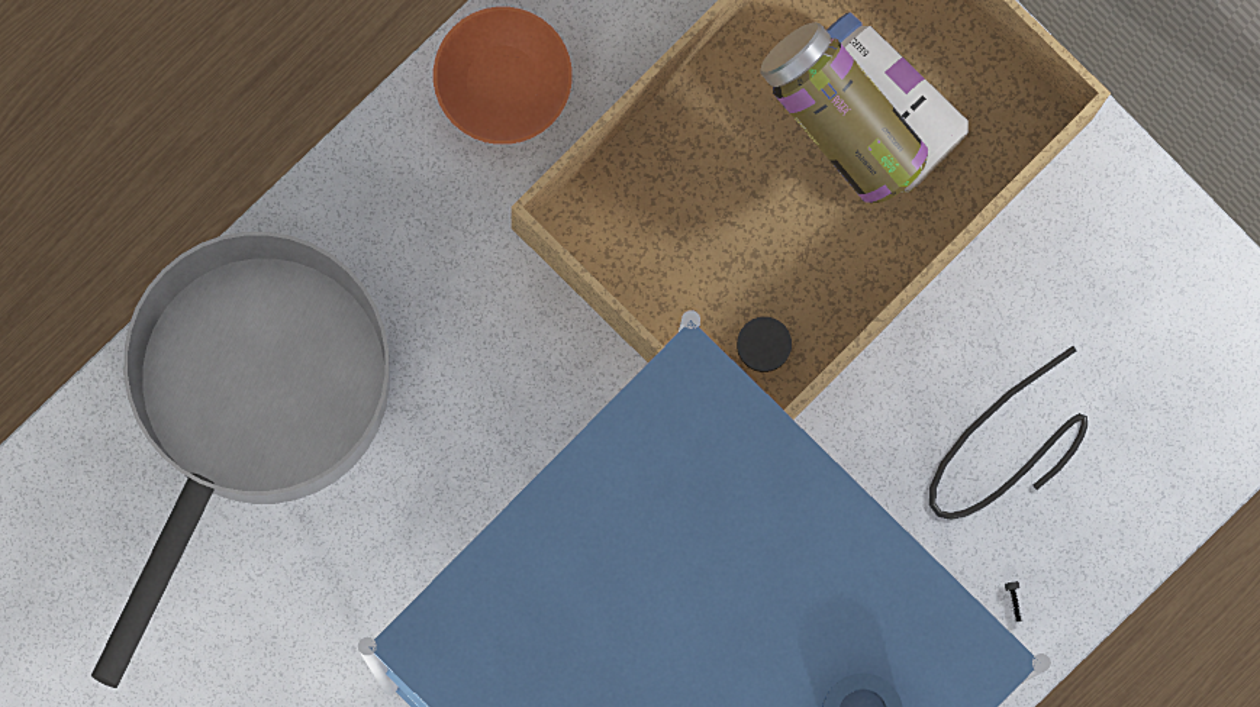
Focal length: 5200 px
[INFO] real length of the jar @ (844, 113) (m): 0.14
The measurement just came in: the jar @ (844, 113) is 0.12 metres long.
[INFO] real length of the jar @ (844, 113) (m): 0.12
